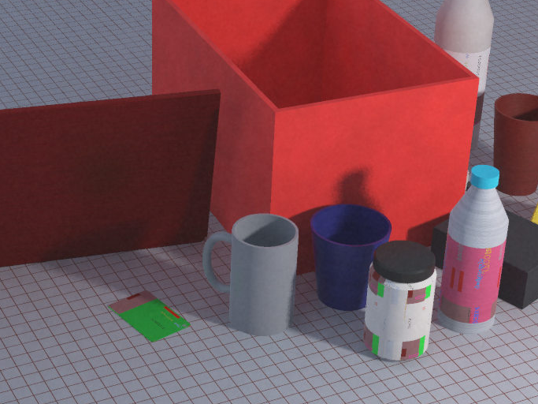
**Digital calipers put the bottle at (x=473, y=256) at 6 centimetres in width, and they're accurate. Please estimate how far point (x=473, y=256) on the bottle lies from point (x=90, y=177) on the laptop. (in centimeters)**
42

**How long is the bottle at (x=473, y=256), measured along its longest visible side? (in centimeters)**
19

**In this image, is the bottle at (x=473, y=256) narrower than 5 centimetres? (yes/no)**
No.

